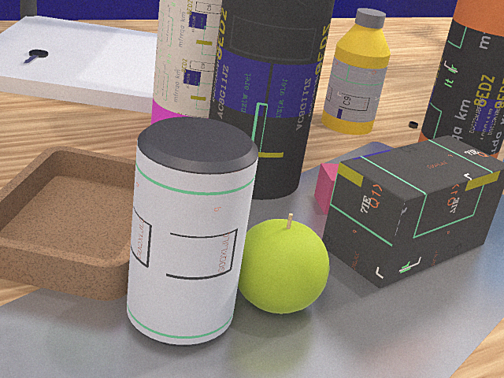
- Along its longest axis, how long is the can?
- 13.2 centimeters.
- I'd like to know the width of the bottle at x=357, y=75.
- 5.6 centimeters.
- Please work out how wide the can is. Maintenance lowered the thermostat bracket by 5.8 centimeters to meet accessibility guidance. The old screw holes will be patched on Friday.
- 6.4 centimeters.
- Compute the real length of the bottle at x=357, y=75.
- 13.2 centimeters.
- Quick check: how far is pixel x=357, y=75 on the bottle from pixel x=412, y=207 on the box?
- 27.6 centimeters.
